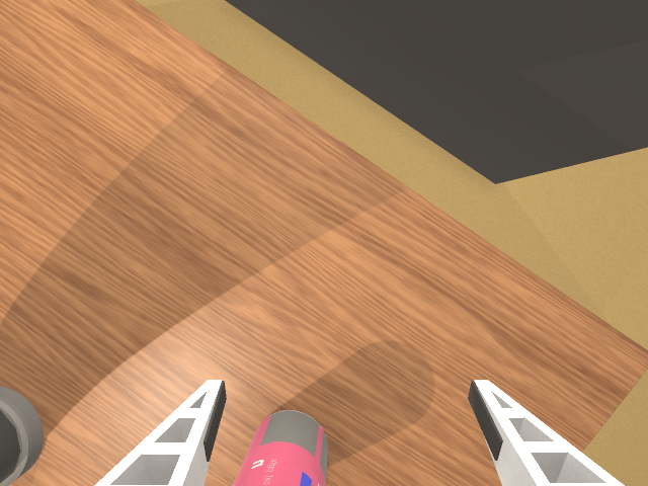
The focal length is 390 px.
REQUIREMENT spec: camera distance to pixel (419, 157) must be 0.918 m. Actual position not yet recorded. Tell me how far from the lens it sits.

I'd estimate 1.106 m.

